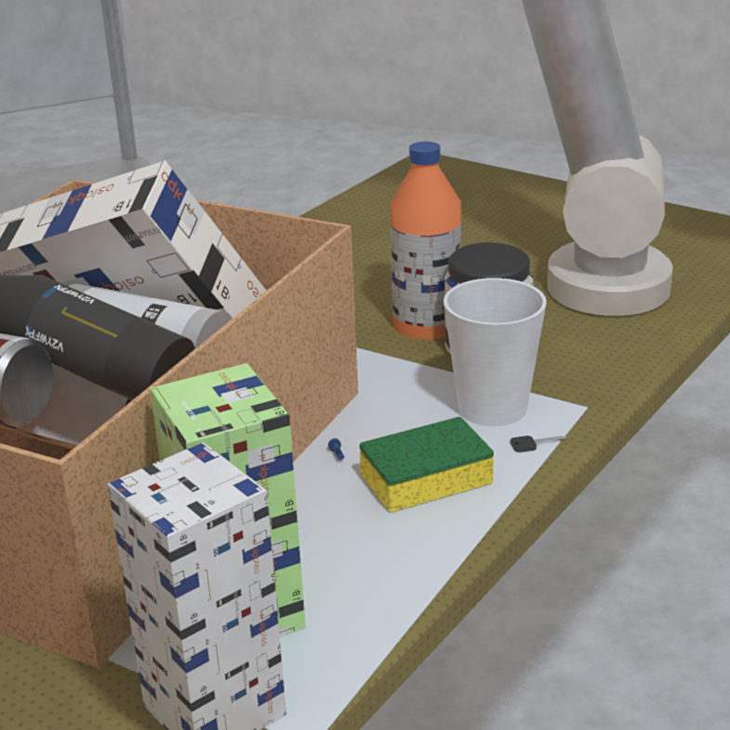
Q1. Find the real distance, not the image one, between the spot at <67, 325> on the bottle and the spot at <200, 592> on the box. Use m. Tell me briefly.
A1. About 0.294 metres apart.

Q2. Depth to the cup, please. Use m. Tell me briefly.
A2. I'd estimate 1.07 metres.

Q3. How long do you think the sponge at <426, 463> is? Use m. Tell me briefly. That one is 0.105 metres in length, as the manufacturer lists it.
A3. It's 0.105 metres long.

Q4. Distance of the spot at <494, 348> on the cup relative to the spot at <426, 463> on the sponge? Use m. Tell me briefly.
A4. It comes to 0.123 metres.

